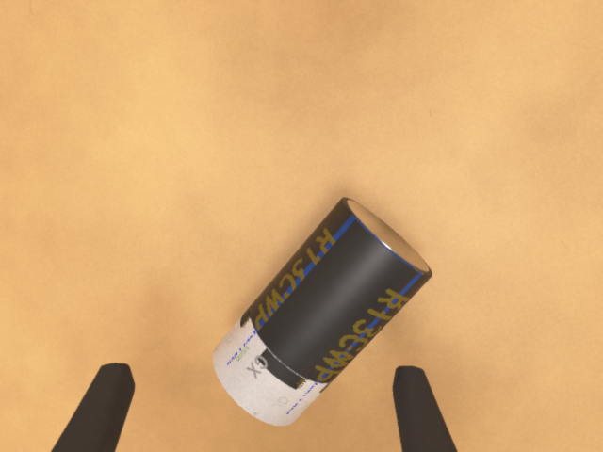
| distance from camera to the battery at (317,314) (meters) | 0.14 |
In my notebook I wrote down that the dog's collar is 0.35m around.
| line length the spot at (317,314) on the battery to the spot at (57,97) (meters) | 0.11 |
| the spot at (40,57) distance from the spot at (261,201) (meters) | 0.09 |
